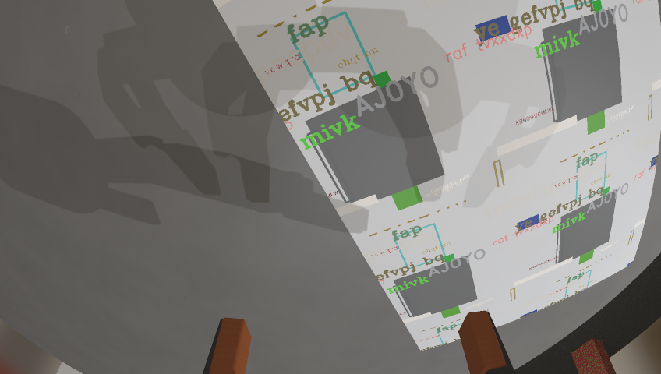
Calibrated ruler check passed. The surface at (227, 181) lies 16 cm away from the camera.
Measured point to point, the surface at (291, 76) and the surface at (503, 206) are 13 cm apart.
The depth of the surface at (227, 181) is 16 cm.
